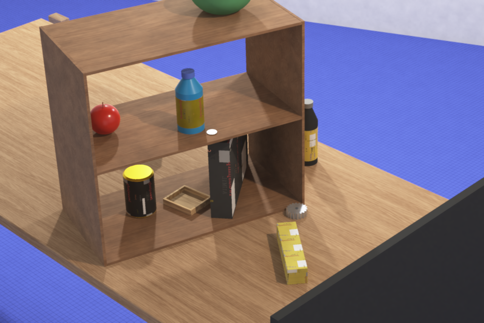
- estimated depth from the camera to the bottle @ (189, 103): 2.49 meters
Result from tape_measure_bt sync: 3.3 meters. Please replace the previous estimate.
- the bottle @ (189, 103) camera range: 3.3 meters
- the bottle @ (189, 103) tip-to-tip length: 0.2 meters
